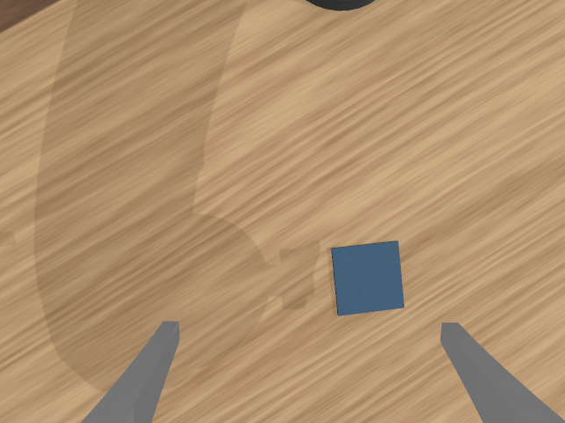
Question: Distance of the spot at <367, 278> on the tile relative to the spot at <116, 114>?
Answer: 205 mm

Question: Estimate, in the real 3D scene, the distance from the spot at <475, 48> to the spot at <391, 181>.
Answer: 114 mm

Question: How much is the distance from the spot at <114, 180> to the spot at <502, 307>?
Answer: 290 mm

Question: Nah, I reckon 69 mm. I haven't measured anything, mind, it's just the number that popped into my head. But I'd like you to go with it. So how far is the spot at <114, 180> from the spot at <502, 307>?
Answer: 290 mm

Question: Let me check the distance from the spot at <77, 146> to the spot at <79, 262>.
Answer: 77 mm

